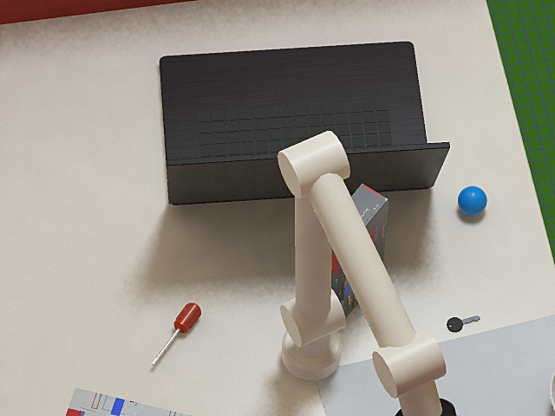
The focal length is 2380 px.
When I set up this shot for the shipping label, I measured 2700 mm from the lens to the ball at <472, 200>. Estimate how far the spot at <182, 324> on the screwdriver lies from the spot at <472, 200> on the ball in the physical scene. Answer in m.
0.36
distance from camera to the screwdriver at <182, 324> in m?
2.63
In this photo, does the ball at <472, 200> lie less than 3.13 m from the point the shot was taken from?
yes
